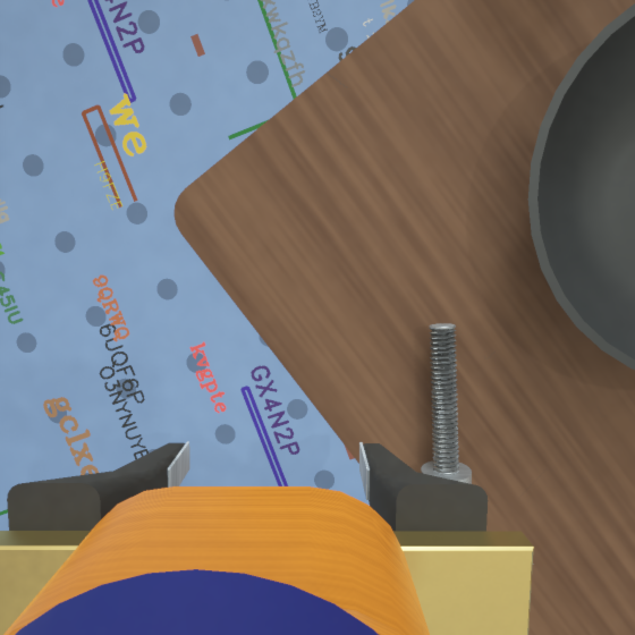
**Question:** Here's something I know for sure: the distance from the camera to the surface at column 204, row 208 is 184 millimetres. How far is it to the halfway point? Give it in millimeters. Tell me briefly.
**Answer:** It works out to 92 millimetres.

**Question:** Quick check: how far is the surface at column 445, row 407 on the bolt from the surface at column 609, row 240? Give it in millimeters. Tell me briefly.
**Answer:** 88 millimetres

